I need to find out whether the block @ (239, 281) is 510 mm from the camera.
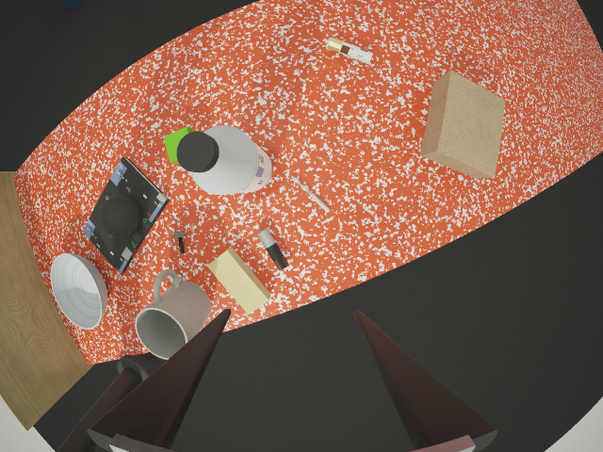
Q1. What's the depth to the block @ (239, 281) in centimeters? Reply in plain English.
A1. Roughly 39.3 cm.

